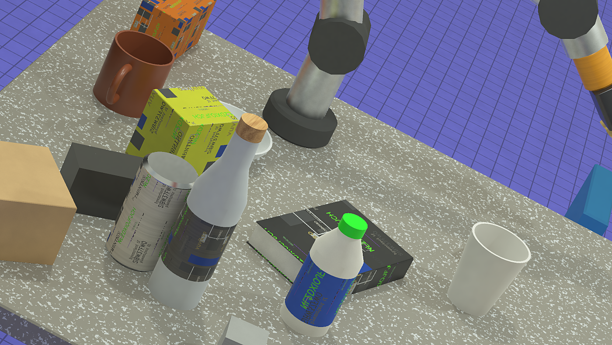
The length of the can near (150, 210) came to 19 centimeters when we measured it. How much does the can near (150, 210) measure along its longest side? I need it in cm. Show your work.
Real span ≈ 19.0 cm (from the question)
Answer: 19.0 cm
